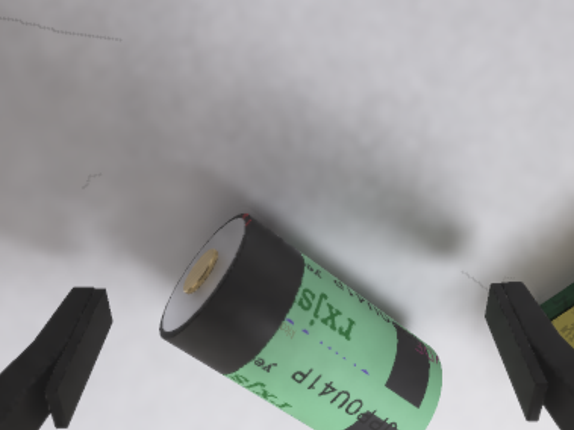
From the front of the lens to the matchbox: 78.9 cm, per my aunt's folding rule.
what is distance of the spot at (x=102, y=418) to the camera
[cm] 18.5
